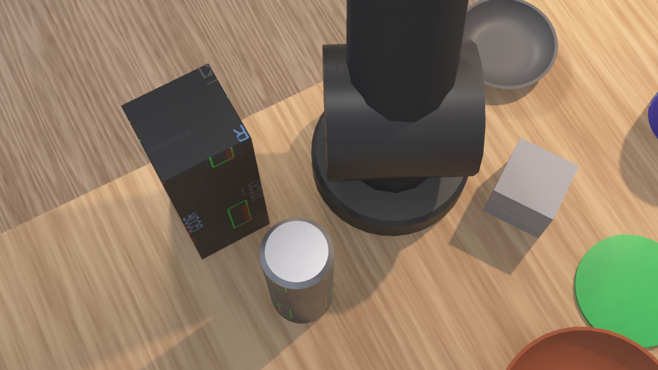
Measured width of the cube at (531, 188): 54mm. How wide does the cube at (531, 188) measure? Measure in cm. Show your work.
Physical size ≈ 5.4 cm (given)
Answer: 5.4 cm
